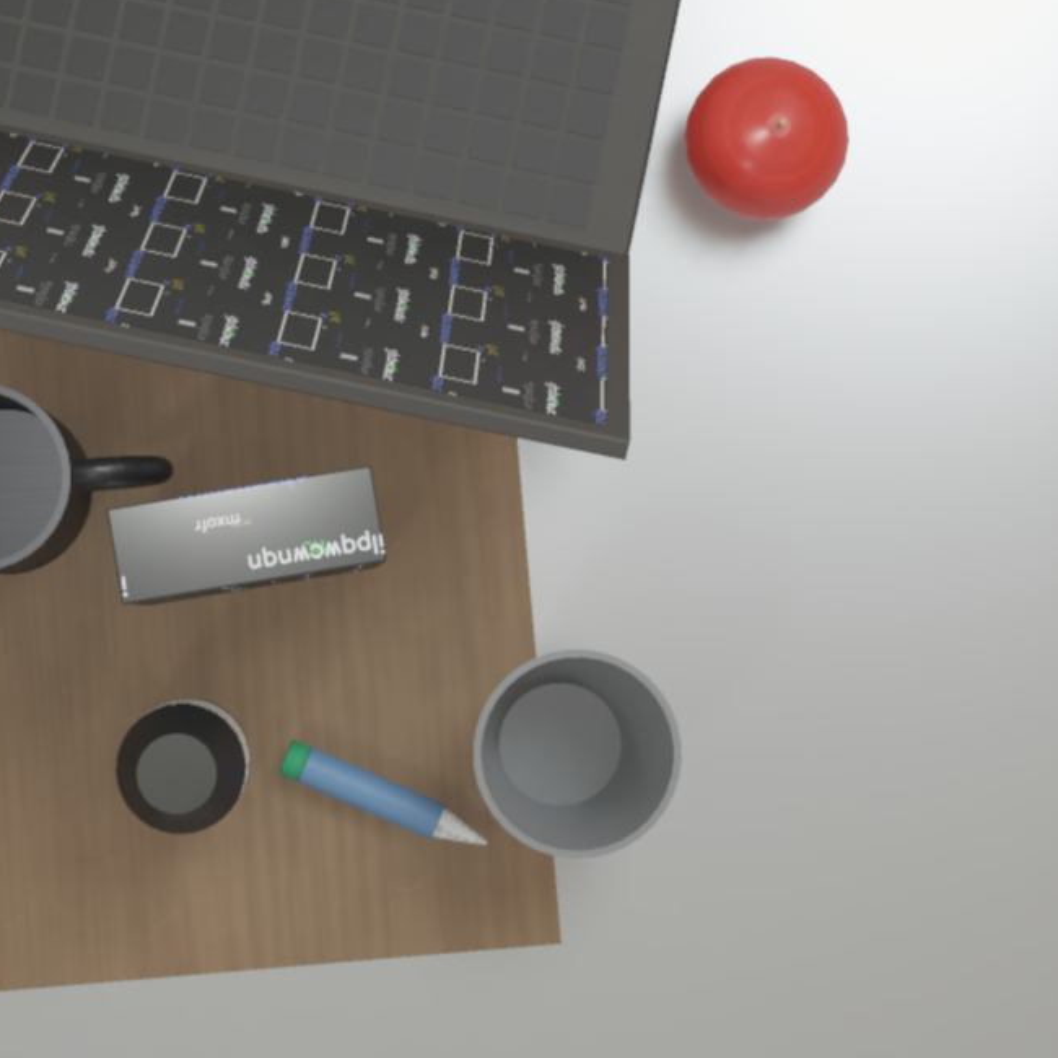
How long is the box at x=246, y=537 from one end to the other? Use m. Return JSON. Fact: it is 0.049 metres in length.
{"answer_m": 0.049}

